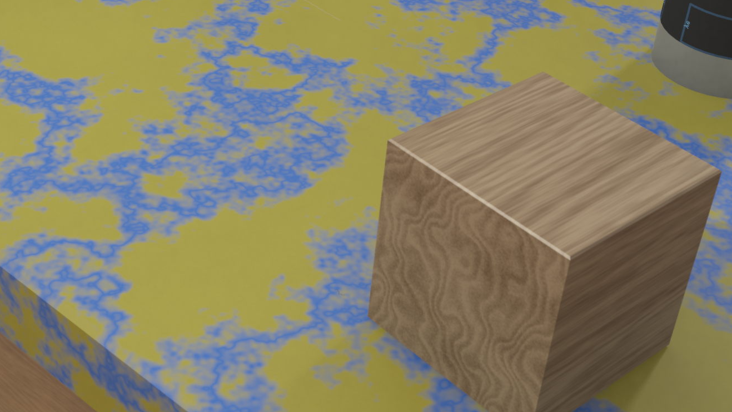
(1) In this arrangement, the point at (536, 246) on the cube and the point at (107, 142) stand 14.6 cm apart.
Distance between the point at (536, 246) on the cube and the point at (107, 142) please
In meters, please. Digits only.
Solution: 0.146
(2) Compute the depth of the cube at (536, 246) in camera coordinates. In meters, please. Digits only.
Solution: 0.241
